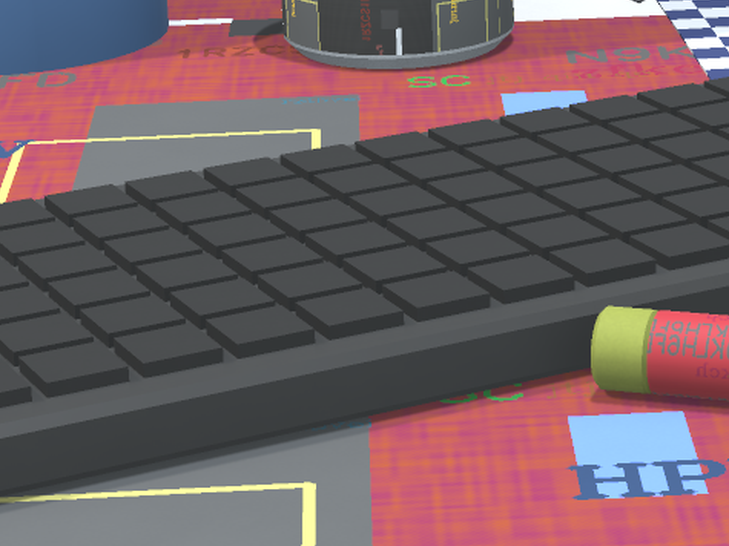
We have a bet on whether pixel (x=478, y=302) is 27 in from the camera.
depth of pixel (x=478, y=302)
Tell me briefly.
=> About 22.7 in from the camera.
